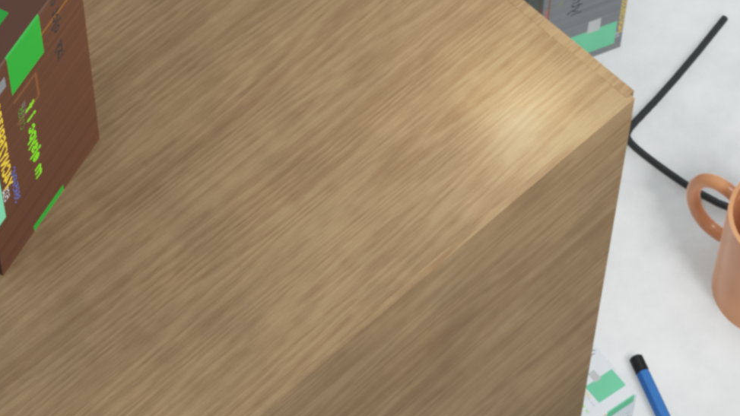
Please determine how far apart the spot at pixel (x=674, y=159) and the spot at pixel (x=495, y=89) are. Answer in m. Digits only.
0.52

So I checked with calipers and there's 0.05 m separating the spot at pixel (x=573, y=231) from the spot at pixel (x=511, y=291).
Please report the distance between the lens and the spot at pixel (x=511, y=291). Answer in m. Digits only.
1.6

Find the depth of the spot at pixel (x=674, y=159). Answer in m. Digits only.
2.05

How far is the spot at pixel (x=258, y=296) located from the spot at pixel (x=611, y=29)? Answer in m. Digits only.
0.66

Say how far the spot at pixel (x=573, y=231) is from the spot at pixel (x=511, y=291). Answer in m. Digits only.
0.05

